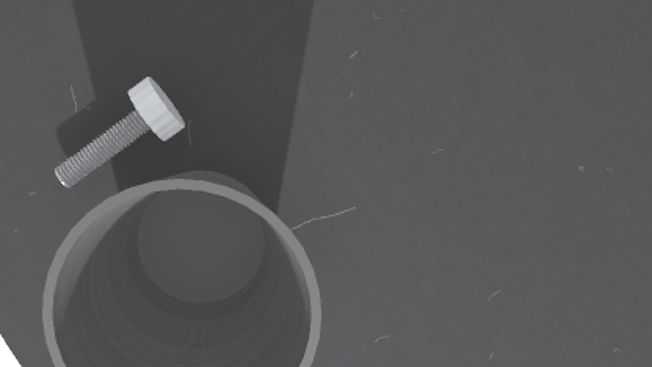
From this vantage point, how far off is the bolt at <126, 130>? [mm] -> 323 millimeters or so.
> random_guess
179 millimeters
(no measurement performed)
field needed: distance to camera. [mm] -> Close to 323 millimeters.
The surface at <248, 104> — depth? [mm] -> The surface at <248, 104> sits about 342 millimeters away.
